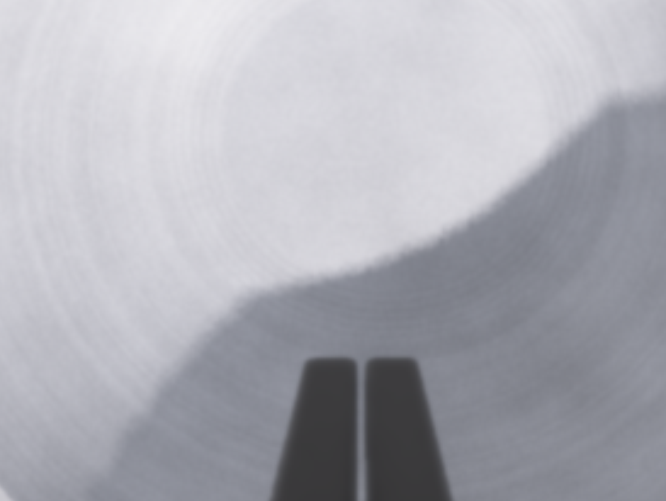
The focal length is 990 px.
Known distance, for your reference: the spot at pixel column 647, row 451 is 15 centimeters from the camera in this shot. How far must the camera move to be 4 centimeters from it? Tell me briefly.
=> Going by the figure you gave, it's 11 centimeters.
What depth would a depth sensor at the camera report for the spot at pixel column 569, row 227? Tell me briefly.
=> That's 16.1 centimeters.
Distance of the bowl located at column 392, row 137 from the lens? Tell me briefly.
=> 15.7 centimeters from the camera.
